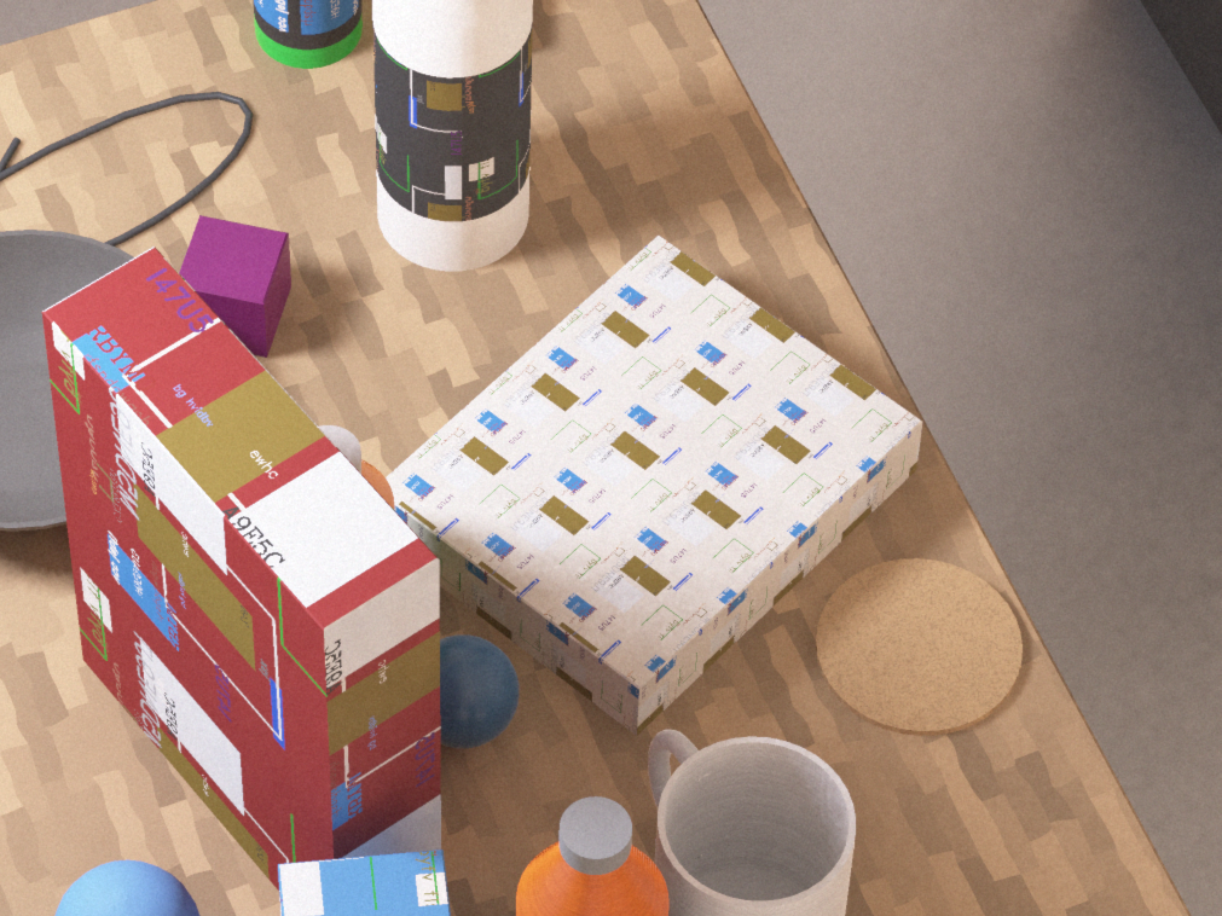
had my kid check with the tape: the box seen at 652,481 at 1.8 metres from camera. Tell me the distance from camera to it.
1.8 metres.
